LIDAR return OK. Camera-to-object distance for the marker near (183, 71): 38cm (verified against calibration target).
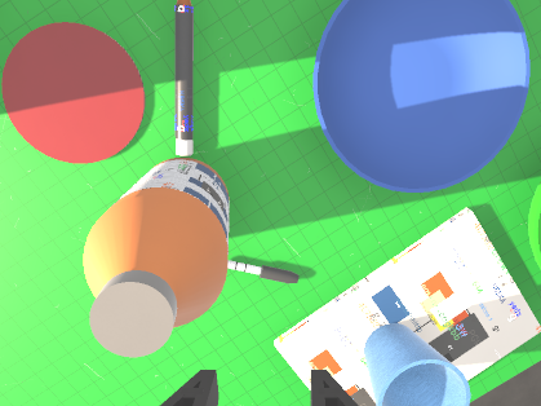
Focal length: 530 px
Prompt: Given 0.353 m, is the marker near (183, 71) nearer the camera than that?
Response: No.

